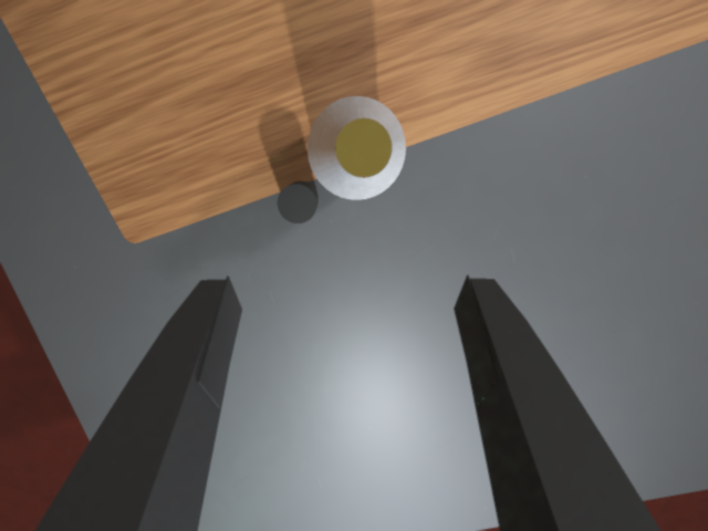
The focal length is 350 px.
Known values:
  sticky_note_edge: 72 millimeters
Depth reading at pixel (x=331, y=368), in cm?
Around 44.7 cm.
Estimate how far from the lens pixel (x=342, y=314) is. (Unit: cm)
42.6 cm.
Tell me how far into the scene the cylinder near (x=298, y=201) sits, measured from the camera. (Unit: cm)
It's roughly 33.9 cm from the lens.
